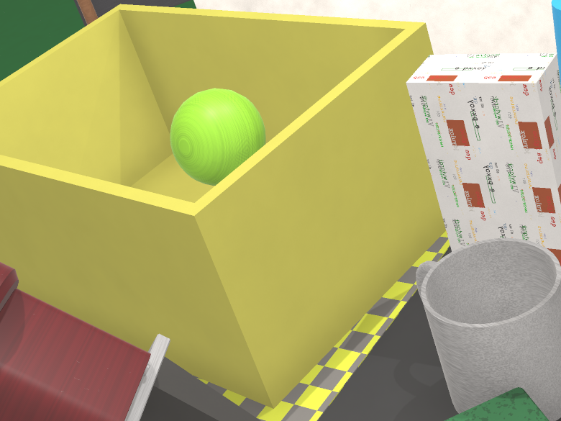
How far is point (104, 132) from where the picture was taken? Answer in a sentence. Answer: The range from the camera to point (104, 132) is 1.077 m.
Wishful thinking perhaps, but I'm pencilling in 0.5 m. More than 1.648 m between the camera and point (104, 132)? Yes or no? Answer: No
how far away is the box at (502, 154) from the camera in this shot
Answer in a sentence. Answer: The box at (502, 154) is at a depth of 0.731 m.
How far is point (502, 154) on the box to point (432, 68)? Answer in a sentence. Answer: A straight line from point (502, 154) on the box to point (432, 68) would be 0.076 m long.
